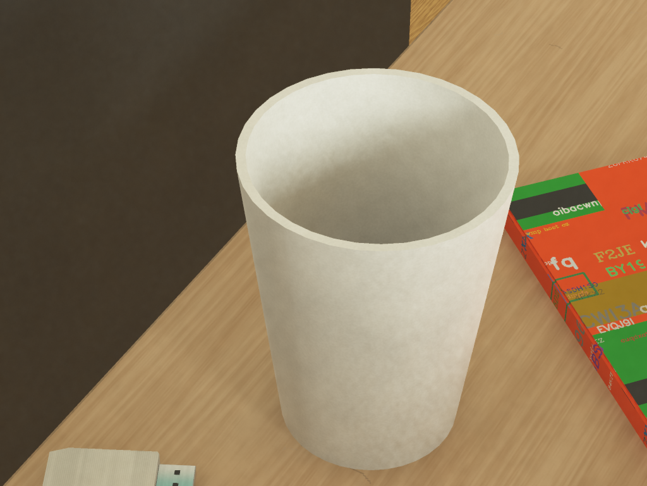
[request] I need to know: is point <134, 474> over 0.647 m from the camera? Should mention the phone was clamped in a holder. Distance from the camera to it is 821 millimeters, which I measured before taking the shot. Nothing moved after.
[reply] yes
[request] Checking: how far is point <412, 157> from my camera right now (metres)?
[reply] The camera sees point <412, 157> at a depth of 0.832 m.
